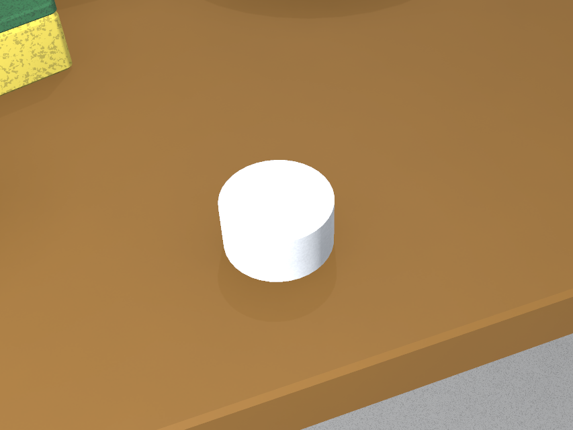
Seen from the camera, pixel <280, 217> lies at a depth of 27 centimetres.
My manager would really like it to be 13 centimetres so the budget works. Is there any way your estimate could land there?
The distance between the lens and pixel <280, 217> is 27 centimetres.
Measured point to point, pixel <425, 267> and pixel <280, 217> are 6 centimetres apart.
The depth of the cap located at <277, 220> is 27 centimetres.
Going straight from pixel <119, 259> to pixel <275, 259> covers 6 centimetres.
